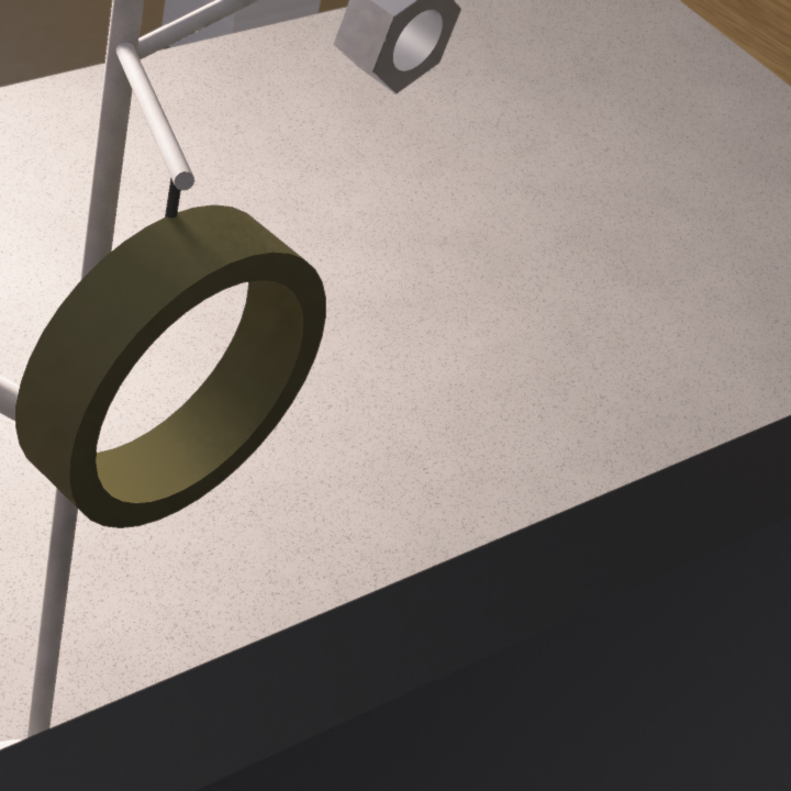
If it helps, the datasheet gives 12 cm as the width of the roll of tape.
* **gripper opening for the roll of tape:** 12 cm
